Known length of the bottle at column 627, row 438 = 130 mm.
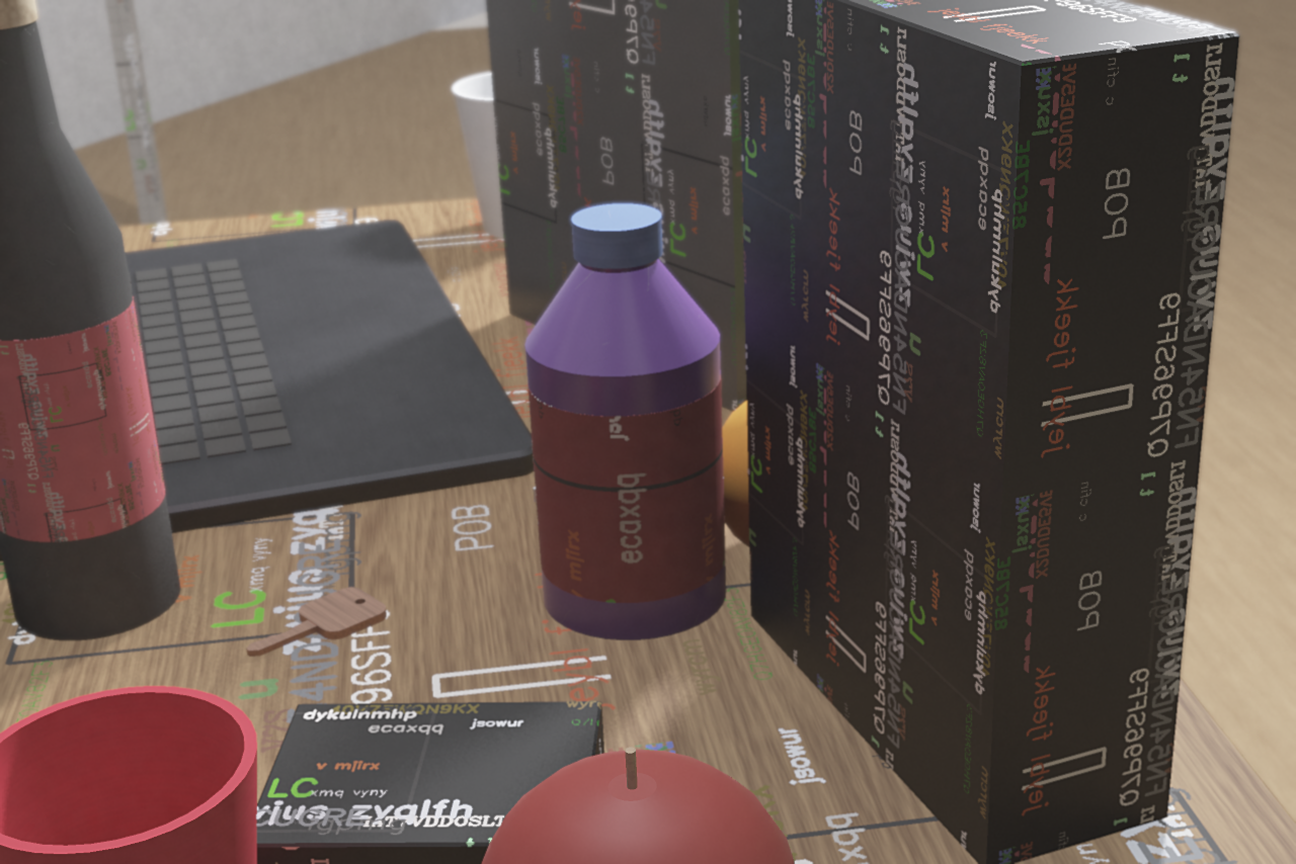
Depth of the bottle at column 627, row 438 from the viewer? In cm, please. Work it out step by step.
Real size = 13.0 cm (as stated)
Edge pixels: (616, 203), (633, 639)
Apparent size = sqrt((633 - 616)^2 + (639 - 203)^2) = 436 px
Focal length ≈ 1810 px
Depth = focal length * real size / apparent size = 1810 * 13.0 / 436 = 54.0 cm
